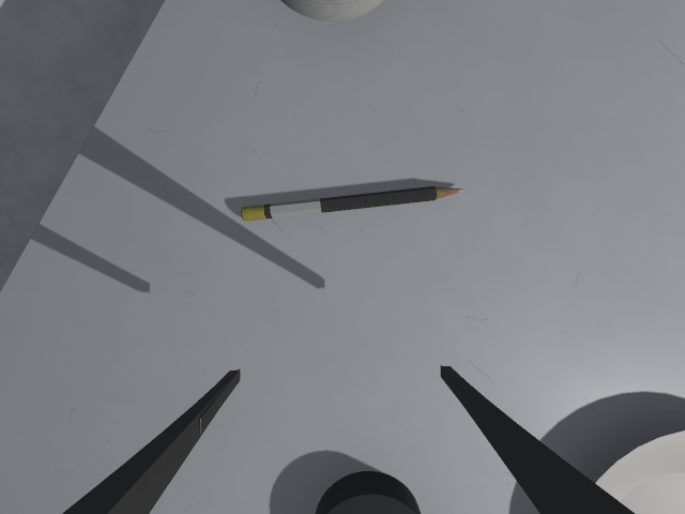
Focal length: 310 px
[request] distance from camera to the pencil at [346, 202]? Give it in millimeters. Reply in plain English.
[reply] 186 mm.
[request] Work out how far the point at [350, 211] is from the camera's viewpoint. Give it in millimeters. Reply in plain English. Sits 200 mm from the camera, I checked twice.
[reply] The depth is 200 mm.
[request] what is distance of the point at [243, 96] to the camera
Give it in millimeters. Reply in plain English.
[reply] 197 mm from the camera.
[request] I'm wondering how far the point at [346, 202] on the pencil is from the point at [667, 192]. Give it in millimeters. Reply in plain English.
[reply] Straight line: 212 mm.
